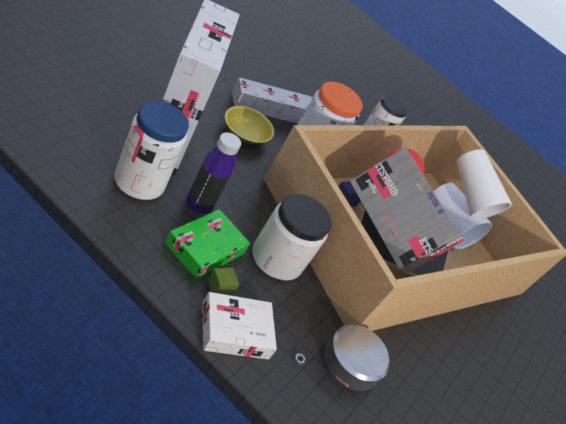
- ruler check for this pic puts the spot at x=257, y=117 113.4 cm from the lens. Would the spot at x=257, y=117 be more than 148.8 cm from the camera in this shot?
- no
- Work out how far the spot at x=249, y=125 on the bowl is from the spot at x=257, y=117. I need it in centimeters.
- 2 cm
